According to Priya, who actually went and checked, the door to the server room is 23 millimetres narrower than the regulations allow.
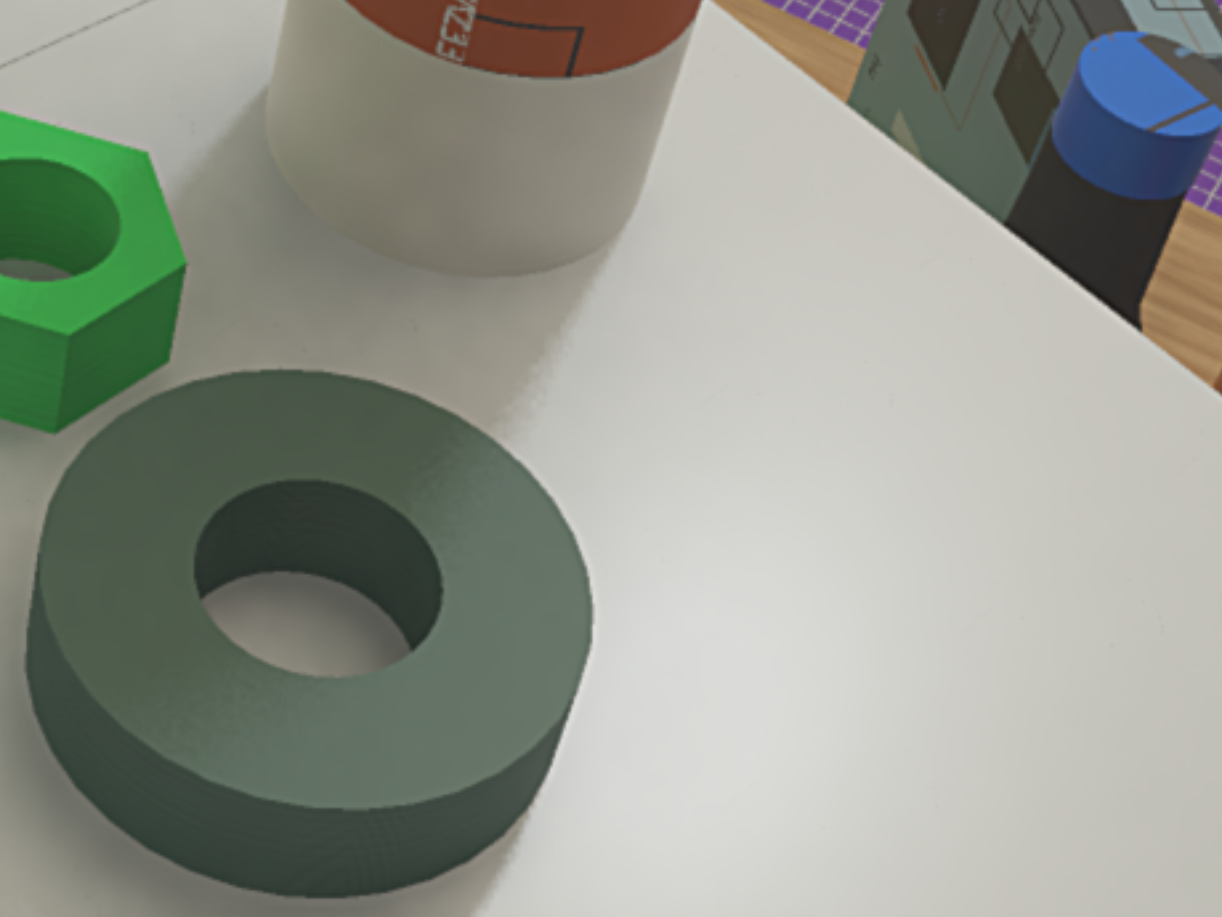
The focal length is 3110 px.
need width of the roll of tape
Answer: 69 millimetres
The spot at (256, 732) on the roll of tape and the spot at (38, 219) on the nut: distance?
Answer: 100 millimetres
